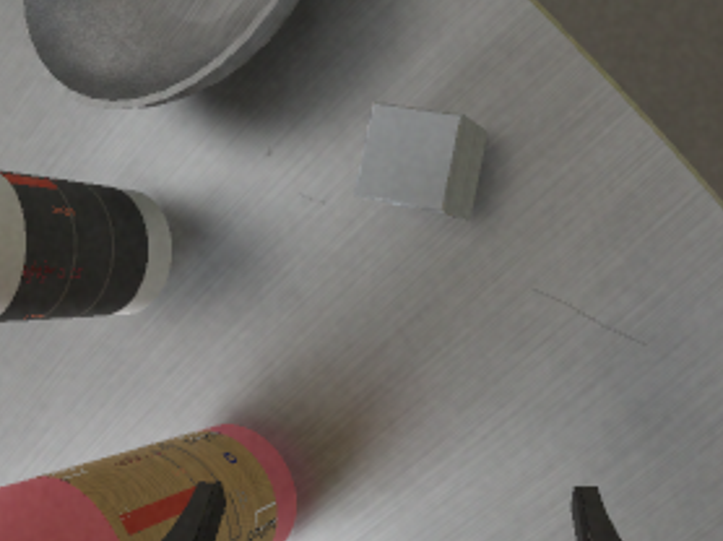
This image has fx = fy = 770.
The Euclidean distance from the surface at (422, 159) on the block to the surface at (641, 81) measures 99.2cm.
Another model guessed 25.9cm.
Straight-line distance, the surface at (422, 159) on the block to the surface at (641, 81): 99.2cm.
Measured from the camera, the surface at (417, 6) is 26.3cm away.
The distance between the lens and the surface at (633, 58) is 110.1cm.
